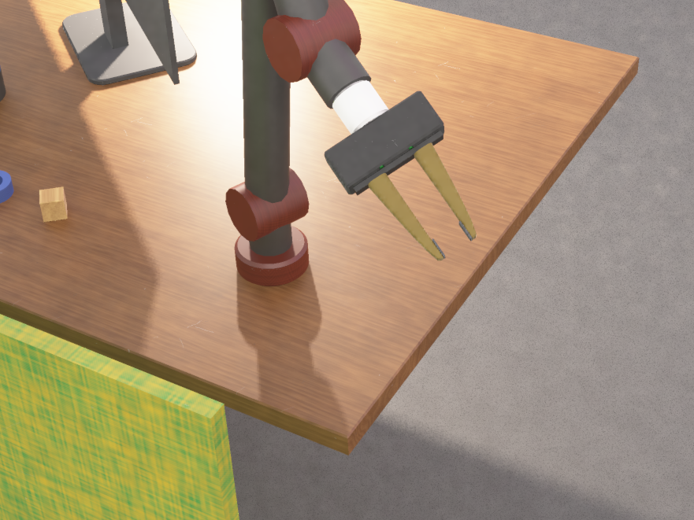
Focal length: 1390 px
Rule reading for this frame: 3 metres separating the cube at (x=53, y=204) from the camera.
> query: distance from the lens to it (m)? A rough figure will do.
The depth is 3 metres.
